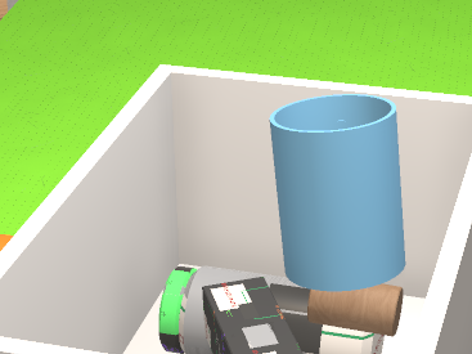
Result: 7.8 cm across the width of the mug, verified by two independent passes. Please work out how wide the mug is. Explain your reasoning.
True size = 7.8 cm (given)
So the width is 7.8 cm.
